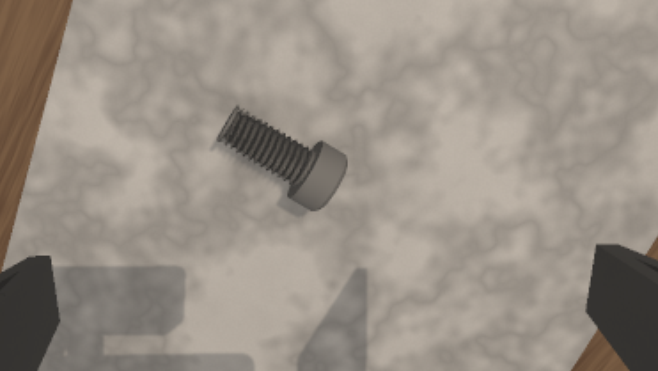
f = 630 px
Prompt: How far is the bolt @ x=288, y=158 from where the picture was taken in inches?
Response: 9 in

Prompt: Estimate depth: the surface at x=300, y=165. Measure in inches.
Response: 9.1 in

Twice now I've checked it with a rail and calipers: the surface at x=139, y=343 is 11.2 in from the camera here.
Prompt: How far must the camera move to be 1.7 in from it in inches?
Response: 9.5 in

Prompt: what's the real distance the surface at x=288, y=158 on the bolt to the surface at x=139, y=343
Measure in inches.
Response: 4.7 in

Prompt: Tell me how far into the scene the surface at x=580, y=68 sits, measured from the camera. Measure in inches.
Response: 10 in

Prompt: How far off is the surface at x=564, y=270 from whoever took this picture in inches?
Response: 11.1 in

